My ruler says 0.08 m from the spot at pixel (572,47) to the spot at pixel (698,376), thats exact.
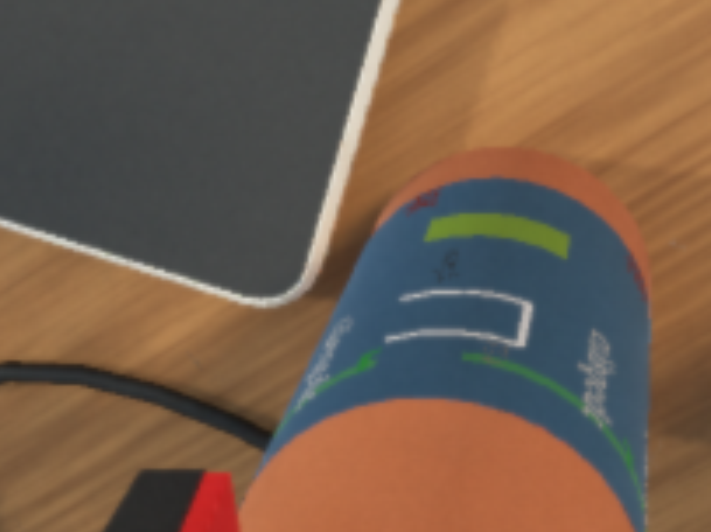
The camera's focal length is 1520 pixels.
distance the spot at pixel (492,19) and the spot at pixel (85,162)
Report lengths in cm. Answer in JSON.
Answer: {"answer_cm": 8.9}
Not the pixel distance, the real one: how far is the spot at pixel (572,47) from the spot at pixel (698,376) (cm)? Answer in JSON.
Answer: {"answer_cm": 8}
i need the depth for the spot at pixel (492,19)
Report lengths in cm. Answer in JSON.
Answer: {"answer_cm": 31.1}
